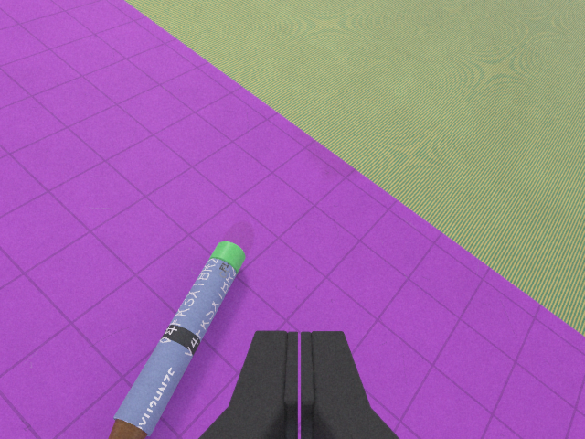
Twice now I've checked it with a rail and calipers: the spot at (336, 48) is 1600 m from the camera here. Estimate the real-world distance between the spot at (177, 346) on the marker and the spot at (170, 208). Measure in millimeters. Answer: About 84 millimeters
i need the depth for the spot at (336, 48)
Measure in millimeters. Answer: I think there's been a mix-up: it looks like 1590 millimeters, not 1600 m.
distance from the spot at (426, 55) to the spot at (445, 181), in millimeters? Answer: About 688 millimeters
